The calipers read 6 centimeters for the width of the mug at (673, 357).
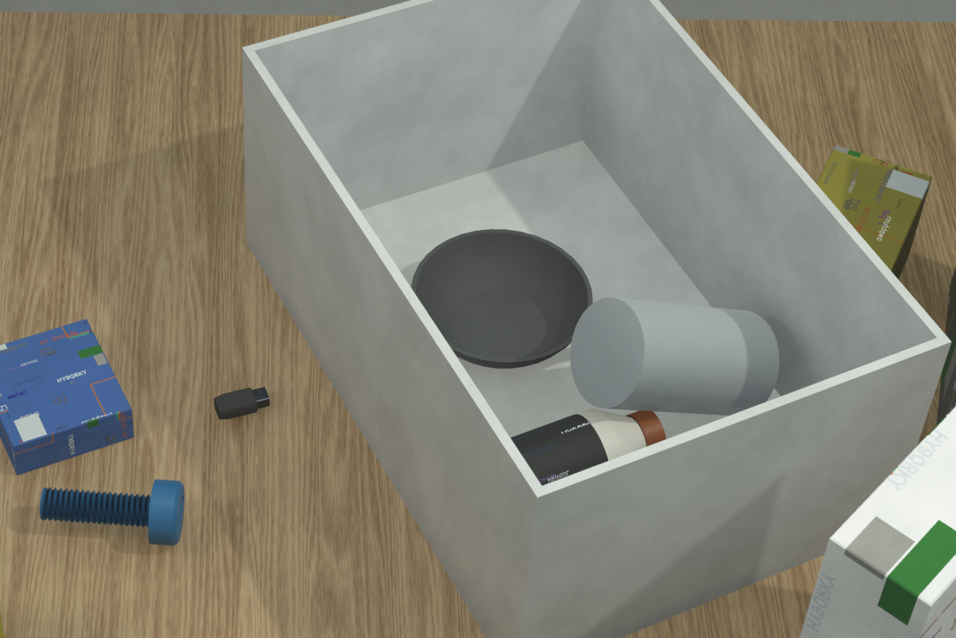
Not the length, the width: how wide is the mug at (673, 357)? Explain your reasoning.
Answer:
Physical size = 6.0 cm (from the question)
There's nothing to calculate: the width is 6.0 cm.
